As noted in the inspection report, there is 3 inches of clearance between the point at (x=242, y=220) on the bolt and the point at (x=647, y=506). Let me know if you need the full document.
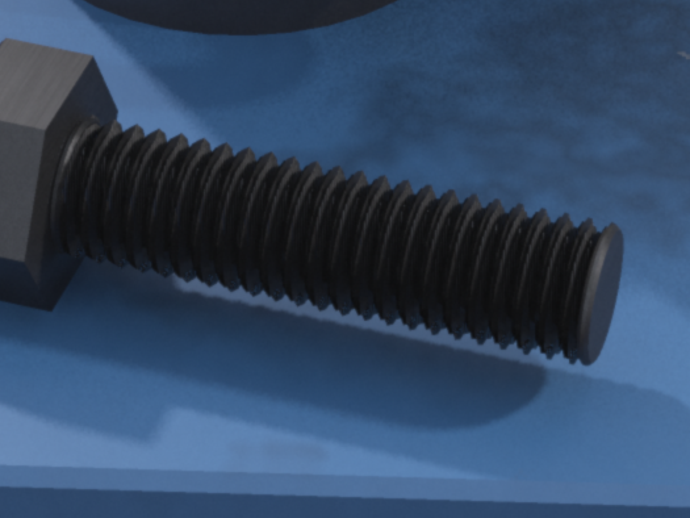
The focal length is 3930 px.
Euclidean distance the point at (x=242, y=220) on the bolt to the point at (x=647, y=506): 3 inches.
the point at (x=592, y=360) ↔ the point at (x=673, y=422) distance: 0.7 inches.
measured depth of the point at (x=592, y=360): 23.7 inches.
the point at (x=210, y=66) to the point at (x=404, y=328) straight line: 3.1 inches.
